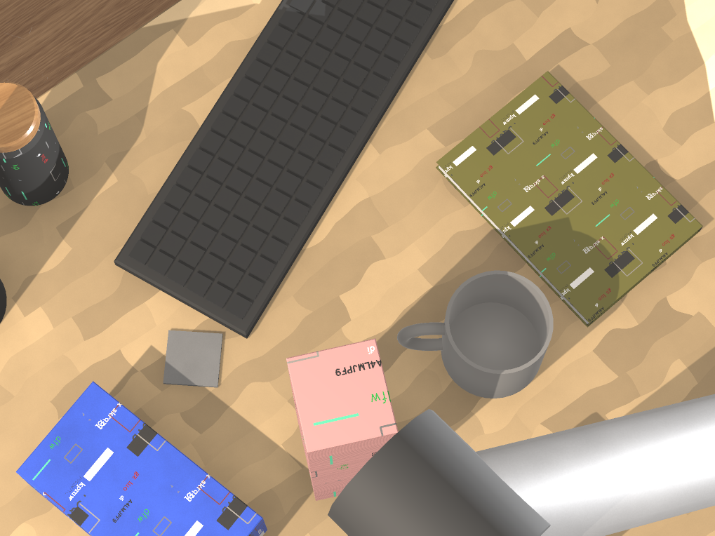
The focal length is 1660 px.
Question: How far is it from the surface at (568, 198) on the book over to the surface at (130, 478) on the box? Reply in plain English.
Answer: The segment joining the surface at (568, 198) on the book and the surface at (130, 478) on the box has a length of 1.4 ft.

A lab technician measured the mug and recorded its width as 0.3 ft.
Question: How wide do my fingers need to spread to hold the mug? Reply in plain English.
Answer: In reality, the mug is 0.3 ft wide.

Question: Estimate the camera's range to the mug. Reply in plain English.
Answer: The range from the camera to the mug is 4.6 ft.

